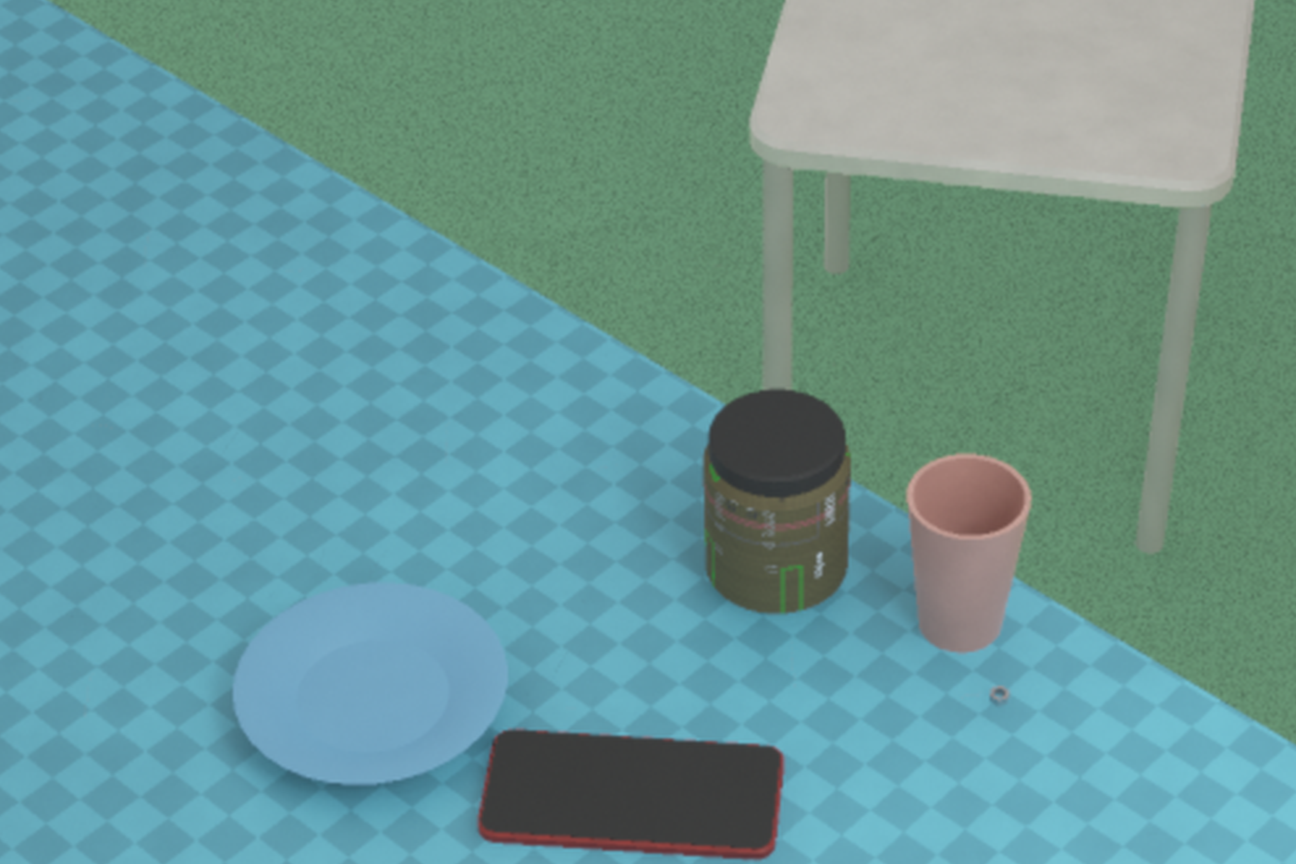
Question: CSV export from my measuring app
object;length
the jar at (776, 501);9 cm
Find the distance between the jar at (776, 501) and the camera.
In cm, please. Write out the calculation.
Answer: Actual size ~ 9.0 cm, as given
Opposite edges: (777, 391), (777, 611)
Size in pixels = 611 - 391 = 220 px
Focal length ~ 2890 px
Distance = focal length * actual size / size in pixels = 2890 * 9.0 / 220 = 118.2 cm
